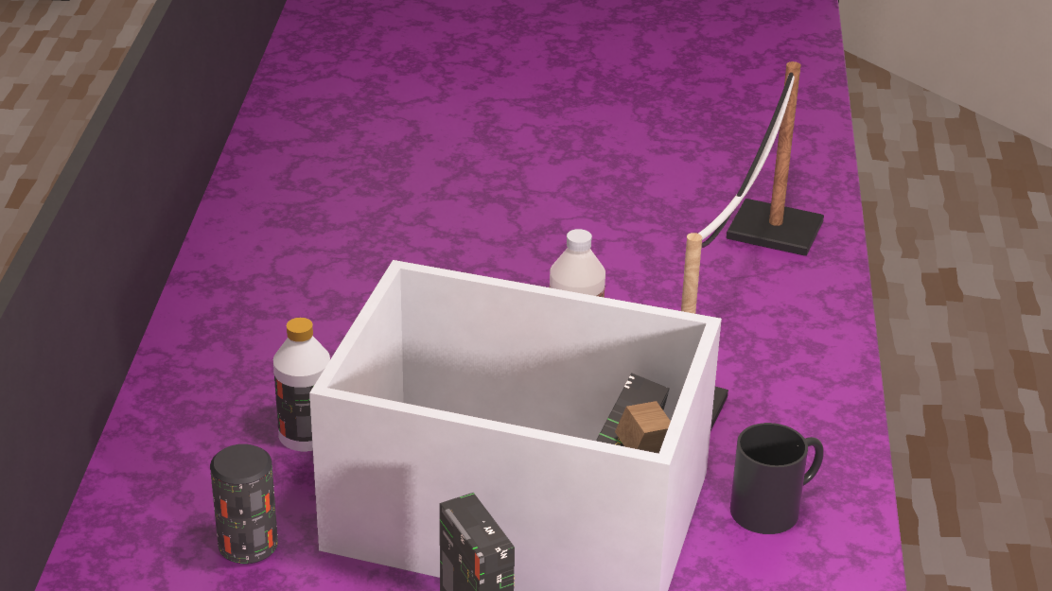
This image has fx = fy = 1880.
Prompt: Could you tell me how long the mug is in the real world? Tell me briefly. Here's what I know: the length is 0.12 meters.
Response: I'll go with the given 0.12 meters.

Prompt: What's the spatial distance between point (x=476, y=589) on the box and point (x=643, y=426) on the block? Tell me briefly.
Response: 0.27 meters

